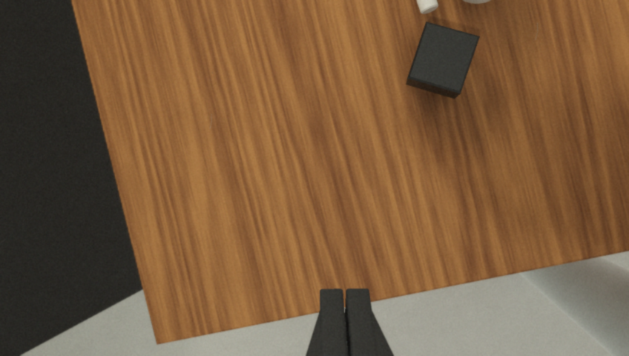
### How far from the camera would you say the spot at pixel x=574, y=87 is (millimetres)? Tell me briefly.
Close to 351 mm.

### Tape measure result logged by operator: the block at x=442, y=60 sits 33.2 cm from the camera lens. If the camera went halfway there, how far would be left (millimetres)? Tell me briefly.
That would be 166 mm.

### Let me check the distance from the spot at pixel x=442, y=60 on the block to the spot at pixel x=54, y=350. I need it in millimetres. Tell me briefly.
It comes to 1168 mm.

